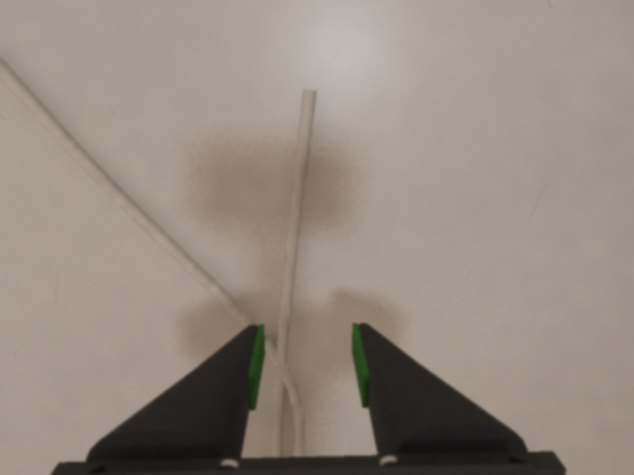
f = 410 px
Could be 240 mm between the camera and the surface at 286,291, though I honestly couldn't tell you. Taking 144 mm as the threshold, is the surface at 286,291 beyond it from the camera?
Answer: Yes.
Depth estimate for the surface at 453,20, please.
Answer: Roughly 190 mm from the viewpoint.
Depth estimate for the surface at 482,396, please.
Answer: Approximately 252 mm.
